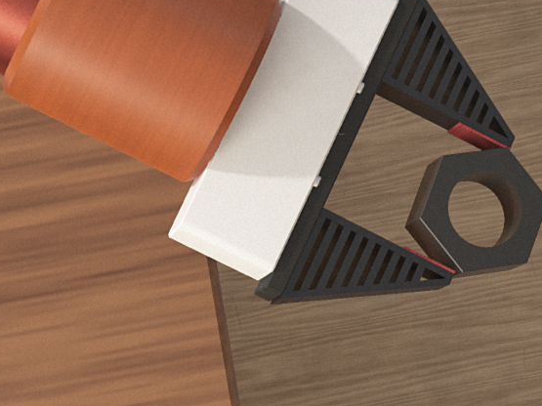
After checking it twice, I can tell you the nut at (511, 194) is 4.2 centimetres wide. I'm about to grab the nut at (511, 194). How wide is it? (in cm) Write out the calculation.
True size = 4.2 cm, as given
Answer: 4.2 cm
